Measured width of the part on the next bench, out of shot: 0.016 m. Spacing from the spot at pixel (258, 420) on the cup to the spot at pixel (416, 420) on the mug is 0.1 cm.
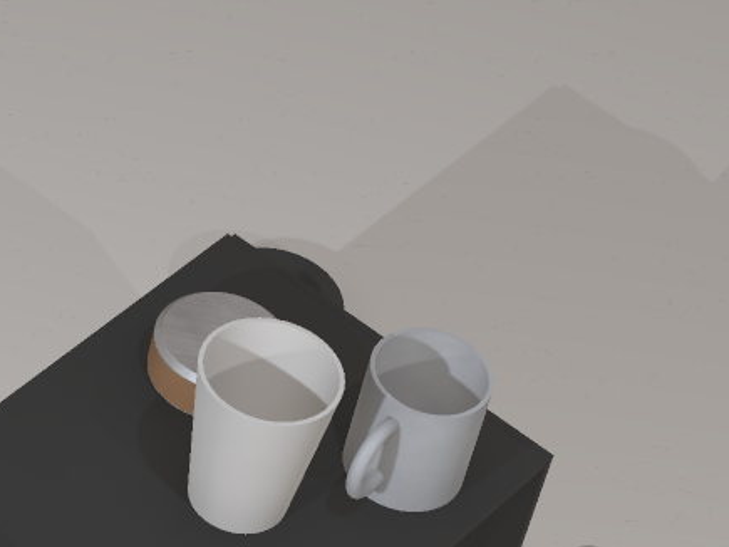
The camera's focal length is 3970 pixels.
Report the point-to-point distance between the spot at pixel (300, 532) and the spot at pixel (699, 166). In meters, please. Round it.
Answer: 0.8 m
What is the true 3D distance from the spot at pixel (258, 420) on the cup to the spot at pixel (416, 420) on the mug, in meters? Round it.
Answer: That 0.1 cm doesn't fit this picture. I'd estimate 0.1 m.
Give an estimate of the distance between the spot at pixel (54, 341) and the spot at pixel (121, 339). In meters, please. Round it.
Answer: 0.4 m
